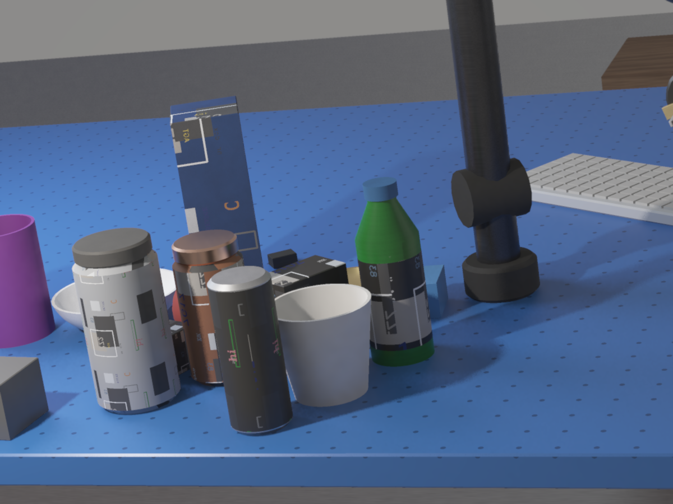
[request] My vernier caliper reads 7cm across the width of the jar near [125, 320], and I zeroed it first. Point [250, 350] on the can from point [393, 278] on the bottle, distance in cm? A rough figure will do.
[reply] 16
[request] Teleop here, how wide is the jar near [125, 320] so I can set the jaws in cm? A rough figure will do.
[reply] 7
